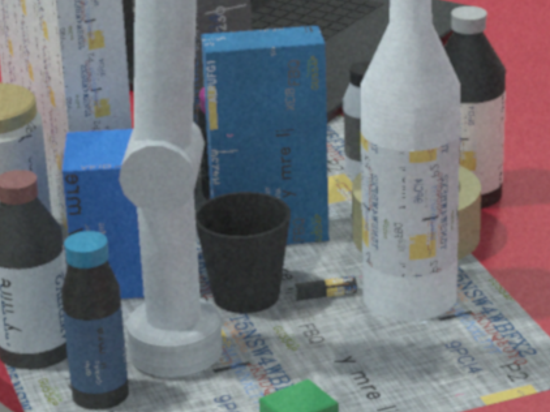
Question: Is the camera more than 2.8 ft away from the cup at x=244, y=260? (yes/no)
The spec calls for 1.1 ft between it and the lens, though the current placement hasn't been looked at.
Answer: yes

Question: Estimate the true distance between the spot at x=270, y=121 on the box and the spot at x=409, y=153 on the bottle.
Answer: ~0.5 ft

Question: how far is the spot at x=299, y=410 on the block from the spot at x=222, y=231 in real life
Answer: ~0.7 ft

